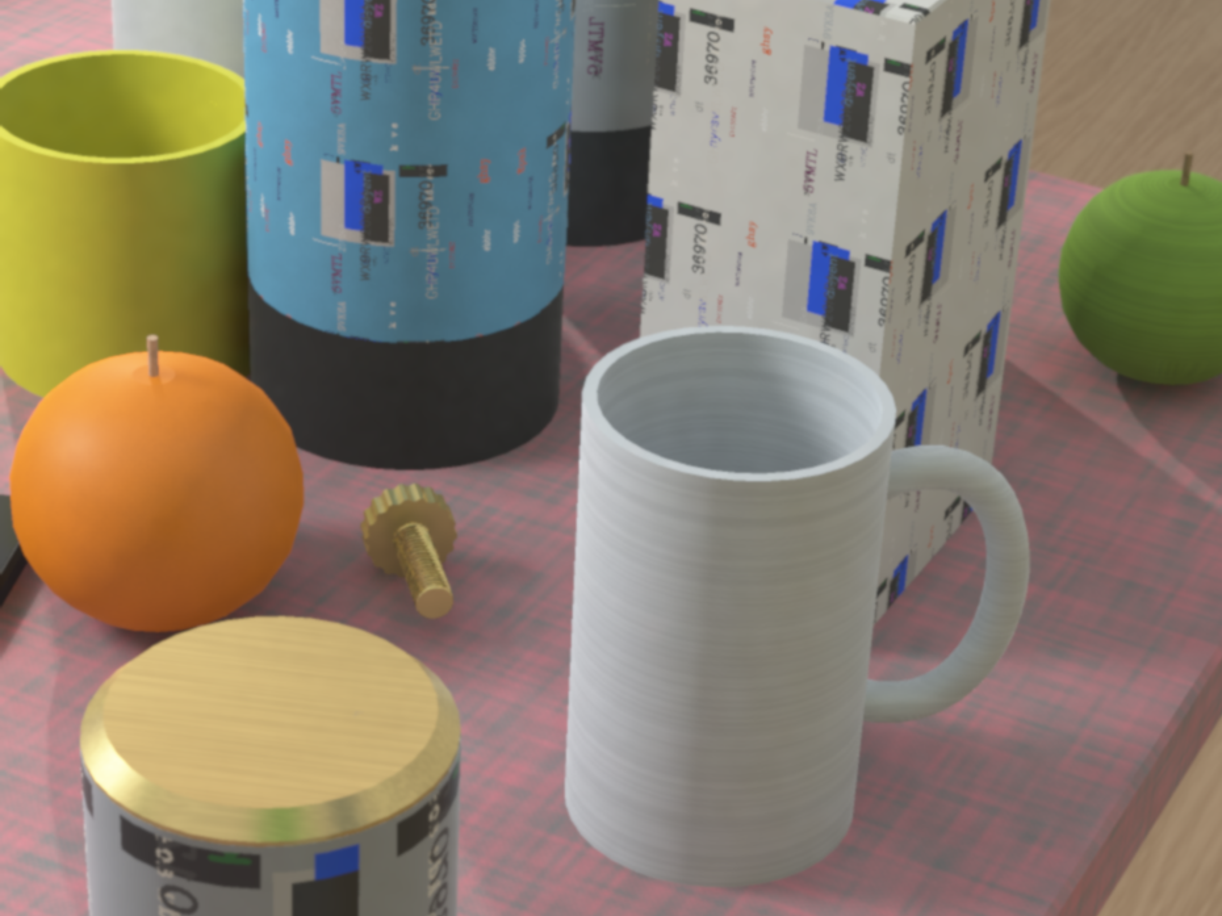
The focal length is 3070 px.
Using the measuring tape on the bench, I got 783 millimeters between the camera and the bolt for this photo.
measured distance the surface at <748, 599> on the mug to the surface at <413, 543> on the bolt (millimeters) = 152
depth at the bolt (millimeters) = 783
